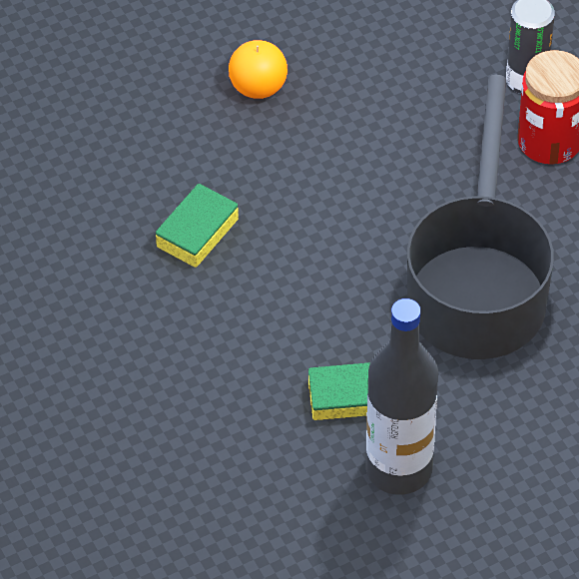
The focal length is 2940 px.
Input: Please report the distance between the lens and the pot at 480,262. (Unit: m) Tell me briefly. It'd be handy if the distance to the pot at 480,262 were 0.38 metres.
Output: In camera coordinates, the pot at 480,262 has a depth of 3.51 metres.
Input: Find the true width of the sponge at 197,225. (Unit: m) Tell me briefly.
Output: The width across the sponge at 197,225 works out to 0.06 metres.
